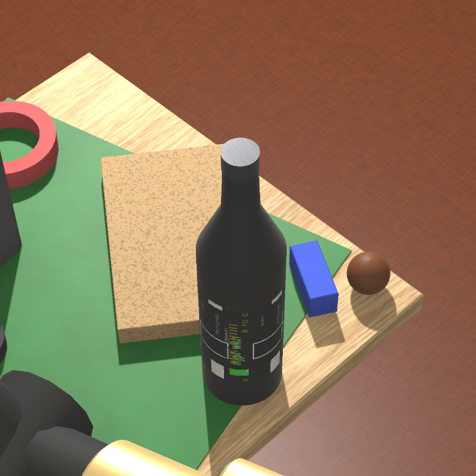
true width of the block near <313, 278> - 34 mm
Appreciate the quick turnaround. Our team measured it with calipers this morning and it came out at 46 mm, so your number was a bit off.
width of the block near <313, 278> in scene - 46 mm
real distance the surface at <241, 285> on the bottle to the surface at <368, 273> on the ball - 311 mm
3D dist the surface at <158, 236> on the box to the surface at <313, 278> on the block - 224 mm
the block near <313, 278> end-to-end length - 102 mm
